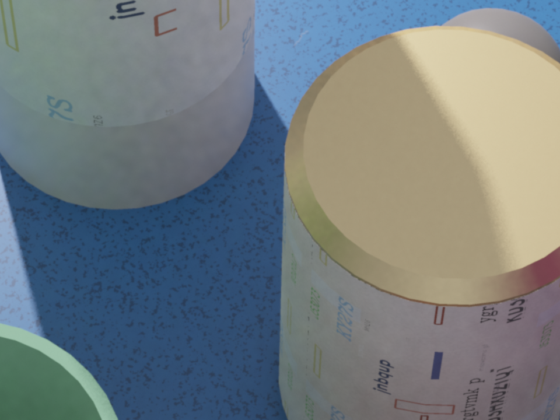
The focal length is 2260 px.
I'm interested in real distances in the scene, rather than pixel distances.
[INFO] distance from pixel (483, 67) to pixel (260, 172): 0.128 m
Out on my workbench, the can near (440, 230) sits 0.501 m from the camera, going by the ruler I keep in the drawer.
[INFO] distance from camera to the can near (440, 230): 0.501 m
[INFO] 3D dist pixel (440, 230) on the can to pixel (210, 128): 0.136 m
